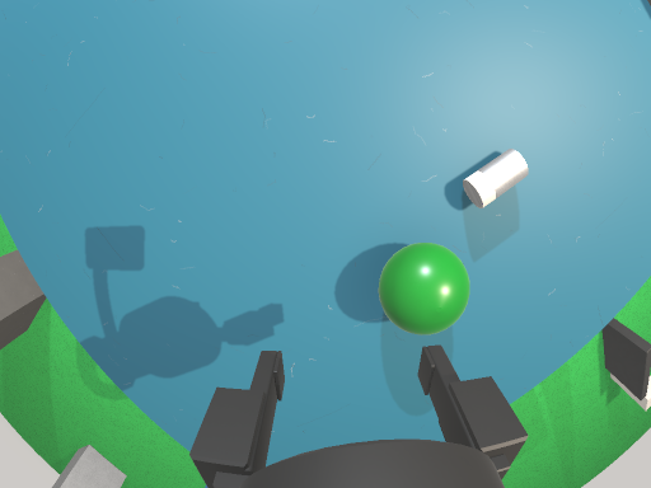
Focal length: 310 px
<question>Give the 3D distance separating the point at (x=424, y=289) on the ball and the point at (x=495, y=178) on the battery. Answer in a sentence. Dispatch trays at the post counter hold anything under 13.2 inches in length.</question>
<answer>As the crow flies, the point at (x=424, y=289) on the ball to the point at (x=495, y=178) on the battery is 4 inches.</answer>
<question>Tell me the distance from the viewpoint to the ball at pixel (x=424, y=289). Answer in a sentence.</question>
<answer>The ball at pixel (x=424, y=289) sits 7.1 inches from the camera.</answer>
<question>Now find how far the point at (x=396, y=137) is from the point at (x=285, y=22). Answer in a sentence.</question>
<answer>Measured in 3D, the distance from the point at (x=285, y=22) to the point at (x=396, y=137) is 4.9 inches.</answer>
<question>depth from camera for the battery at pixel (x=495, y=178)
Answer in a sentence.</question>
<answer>Along the camera's viewing axis, the battery at pixel (x=495, y=178) is 7.8 inches out.</answer>
